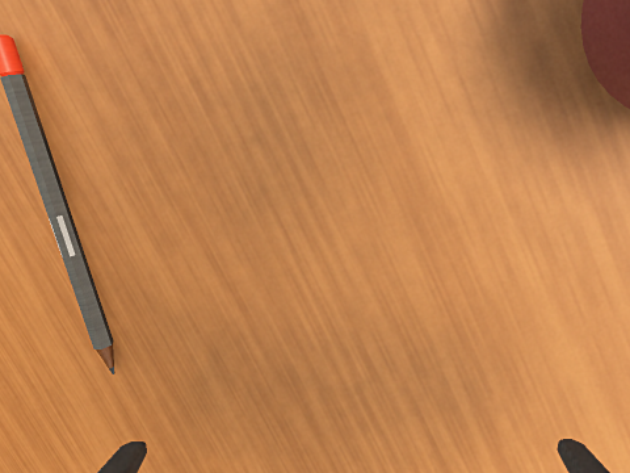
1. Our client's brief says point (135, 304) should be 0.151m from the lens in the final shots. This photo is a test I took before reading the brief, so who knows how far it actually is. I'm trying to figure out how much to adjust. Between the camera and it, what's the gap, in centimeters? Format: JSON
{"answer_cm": 19.1}
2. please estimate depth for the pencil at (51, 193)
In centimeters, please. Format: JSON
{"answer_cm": 18}
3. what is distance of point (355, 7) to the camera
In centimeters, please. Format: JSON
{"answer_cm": 13.3}
